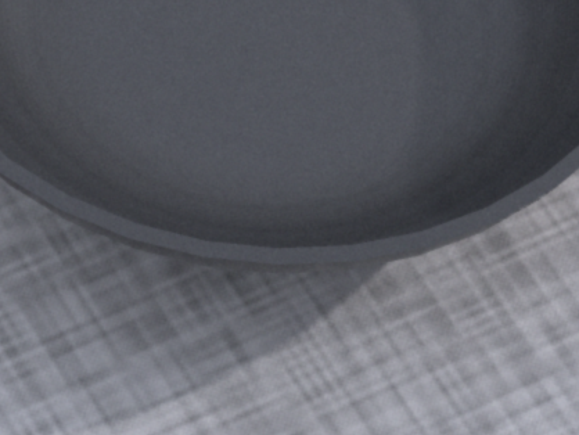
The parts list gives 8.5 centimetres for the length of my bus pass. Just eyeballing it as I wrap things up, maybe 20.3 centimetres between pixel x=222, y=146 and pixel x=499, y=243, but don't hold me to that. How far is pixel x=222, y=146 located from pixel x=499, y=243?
4.8 centimetres

